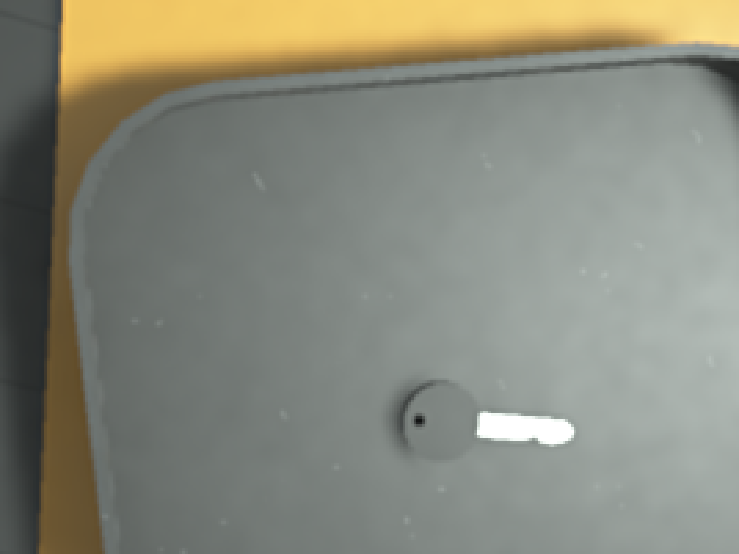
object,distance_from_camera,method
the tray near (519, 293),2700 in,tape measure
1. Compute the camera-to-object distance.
Roughly 13.9 in. The 2700 in figure must have the wrong number or unit.
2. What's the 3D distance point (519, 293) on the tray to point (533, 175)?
It comes to 1.6 in.
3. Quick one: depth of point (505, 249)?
About 13.8 in.
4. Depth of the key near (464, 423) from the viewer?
Maybe 13.7 in.
